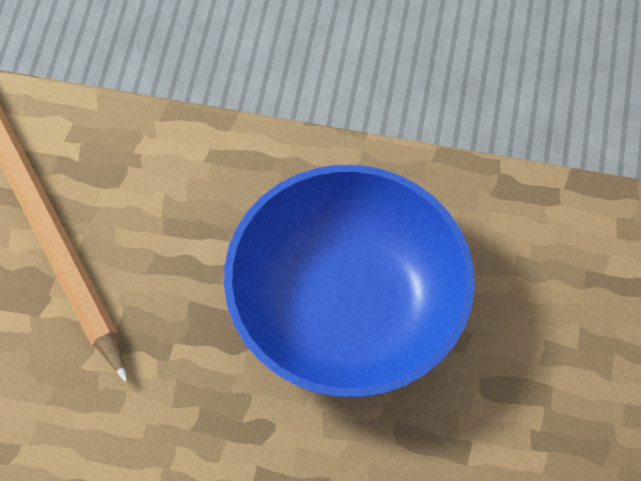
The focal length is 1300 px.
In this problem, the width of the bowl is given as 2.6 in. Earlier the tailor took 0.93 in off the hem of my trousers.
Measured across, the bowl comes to 2.6 in.
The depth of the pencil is 14.5 in.
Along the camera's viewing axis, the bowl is 14.3 in out.
